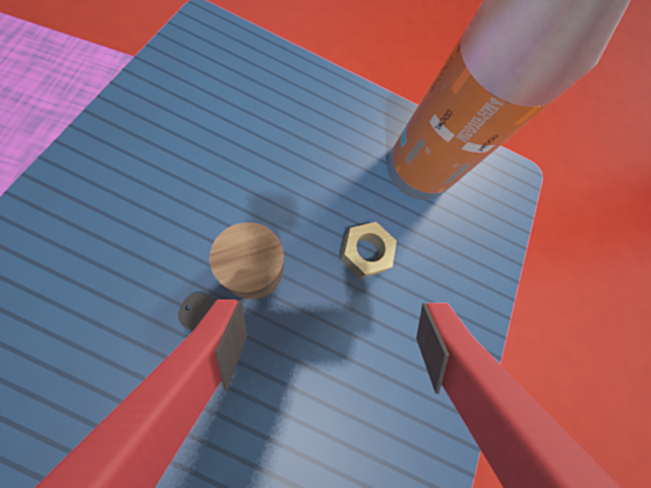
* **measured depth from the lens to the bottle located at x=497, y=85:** 15.3 centimetres.
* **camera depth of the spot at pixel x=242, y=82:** 28 centimetres.
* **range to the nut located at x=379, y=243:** 24.1 centimetres.
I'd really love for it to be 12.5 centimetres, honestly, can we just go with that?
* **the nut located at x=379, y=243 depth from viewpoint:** 24.1 centimetres.
